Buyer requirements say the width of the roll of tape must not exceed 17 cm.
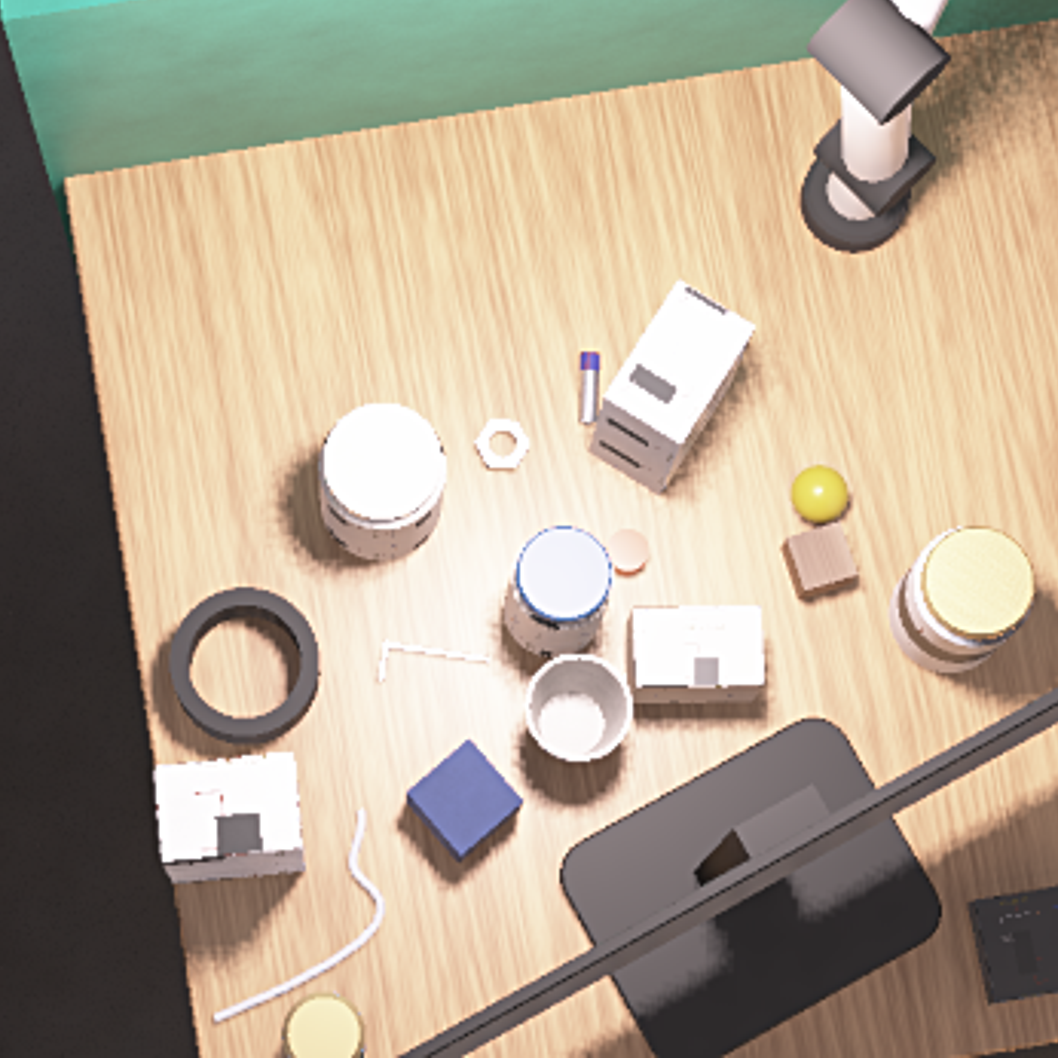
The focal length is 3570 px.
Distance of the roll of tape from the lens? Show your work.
Actual span ≈ 9.8 cm
Opposite edges: (172, 666), (319, 666)
Span in the image = 319 − 172 = 147 px
Distance = focal length × actual span ÷ span in the image = 3570 × 9.8 ÷ 147 = 238.0 cm
